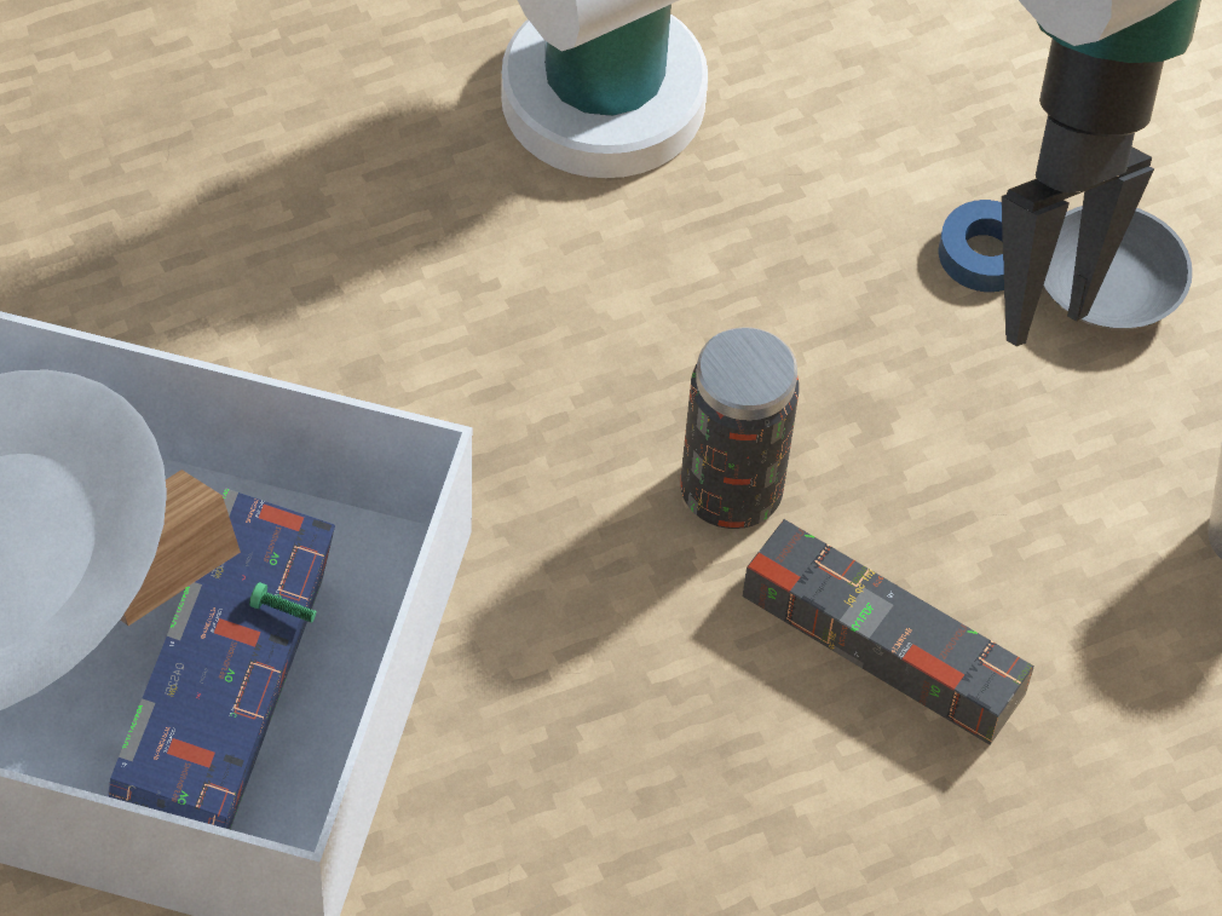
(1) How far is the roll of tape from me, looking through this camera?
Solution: 2.15 metres
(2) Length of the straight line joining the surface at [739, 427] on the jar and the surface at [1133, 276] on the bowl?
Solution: 0.36 metres
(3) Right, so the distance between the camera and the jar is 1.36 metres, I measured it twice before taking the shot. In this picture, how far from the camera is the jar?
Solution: 1.36 metres
